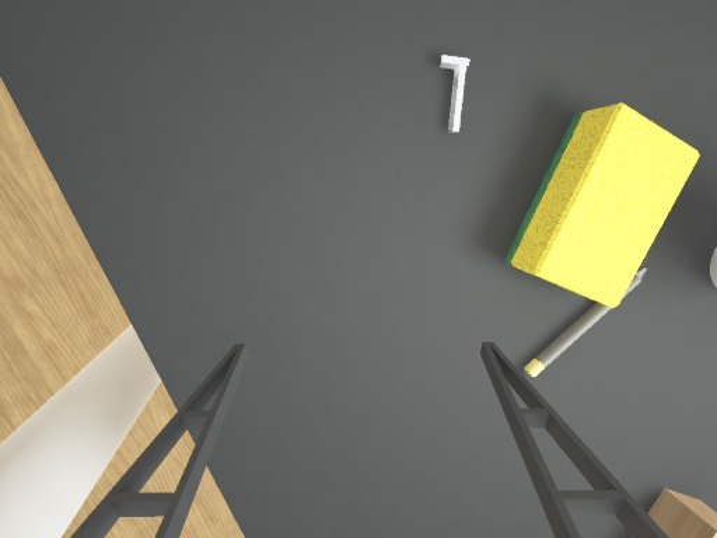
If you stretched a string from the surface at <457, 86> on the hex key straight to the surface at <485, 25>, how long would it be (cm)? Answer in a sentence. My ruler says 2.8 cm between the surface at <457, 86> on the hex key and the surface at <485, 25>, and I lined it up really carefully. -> A string stretched from the surface at <457, 86> on the hex key to the surface at <485, 25> would measure 2.8 cm.
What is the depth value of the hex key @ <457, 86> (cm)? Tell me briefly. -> The depth of the hex key @ <457, 86> is 15 cm.
